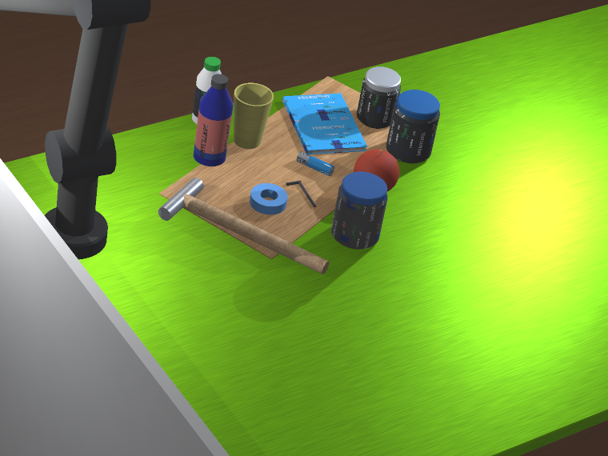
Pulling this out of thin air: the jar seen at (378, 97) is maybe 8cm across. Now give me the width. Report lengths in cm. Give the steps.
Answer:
Depth ~ 346.5 cm
Edge pixels: (360, 93), (396, 101)
Apparent size = sqrt((396 - 360)**2 + (101 - 93)**2) = 37 px
Focal length ~ 1830 px
True size = depth * apparent size / focal length = 346.5 * 37 / 1830 = 7.0 cm
